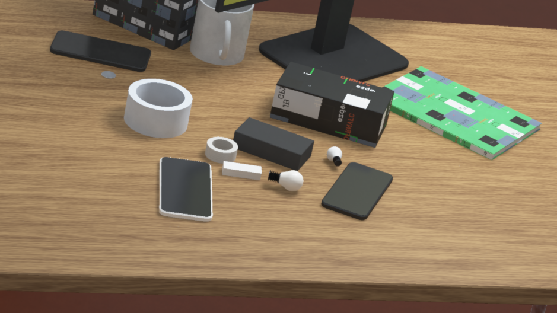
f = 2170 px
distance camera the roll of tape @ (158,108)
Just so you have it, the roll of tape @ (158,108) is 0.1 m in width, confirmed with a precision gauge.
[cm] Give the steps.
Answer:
True size = 10.0 cm, as given
Opposite edges: (126, 102), (189, 114)
Size in pixels = sqrt((189 - 126)**2 + (114 - 102)**2) = 64 px
Distance from the camera = focal length * true size / size in pixels = 2170 * 10.0 / 64 = 339.1 cm
